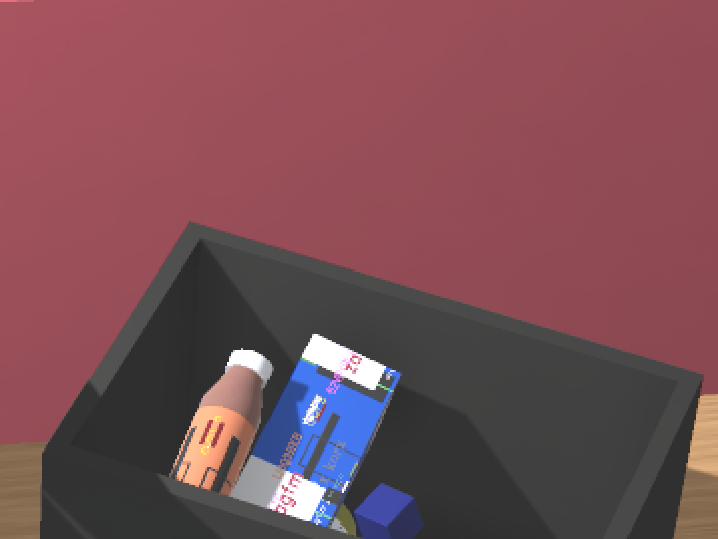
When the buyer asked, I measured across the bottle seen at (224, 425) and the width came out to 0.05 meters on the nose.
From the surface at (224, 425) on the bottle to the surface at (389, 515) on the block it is 0.16 meters.
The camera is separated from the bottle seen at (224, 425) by 3.26 meters.
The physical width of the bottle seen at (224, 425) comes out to 0.05 meters.
